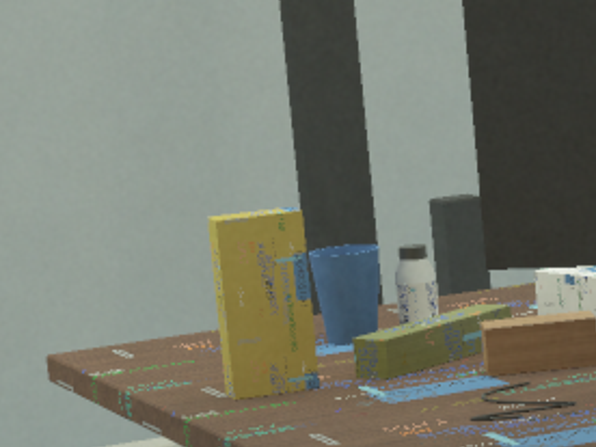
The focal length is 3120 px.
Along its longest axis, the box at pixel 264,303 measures 0.18 m.
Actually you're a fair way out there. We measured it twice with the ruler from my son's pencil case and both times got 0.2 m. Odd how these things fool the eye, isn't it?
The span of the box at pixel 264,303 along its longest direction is 0.2 m.
